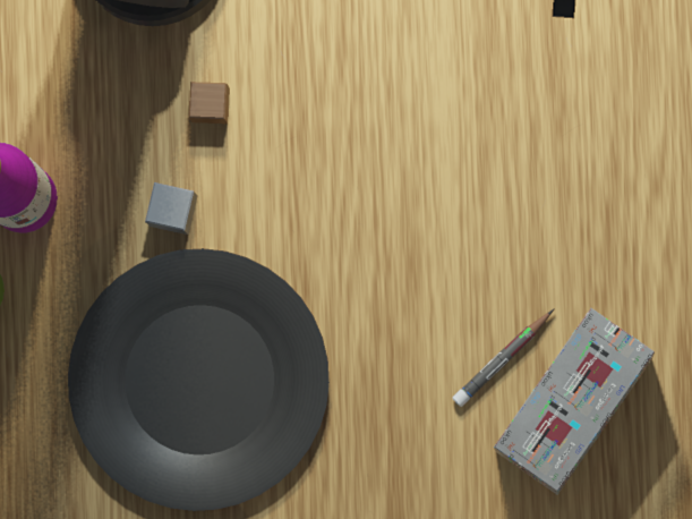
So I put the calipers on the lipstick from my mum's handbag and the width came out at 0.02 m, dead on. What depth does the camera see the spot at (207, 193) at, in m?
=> 3.03
